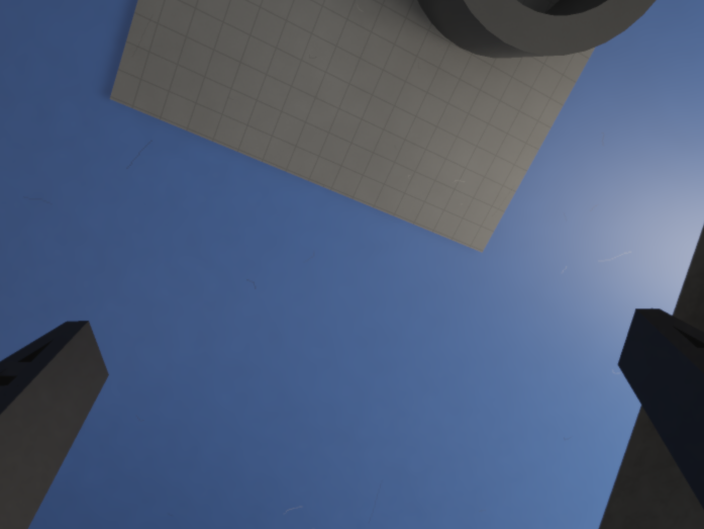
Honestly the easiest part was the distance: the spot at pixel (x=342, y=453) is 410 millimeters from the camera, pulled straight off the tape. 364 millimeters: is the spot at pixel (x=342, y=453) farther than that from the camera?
yes
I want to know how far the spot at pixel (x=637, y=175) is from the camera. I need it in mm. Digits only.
360
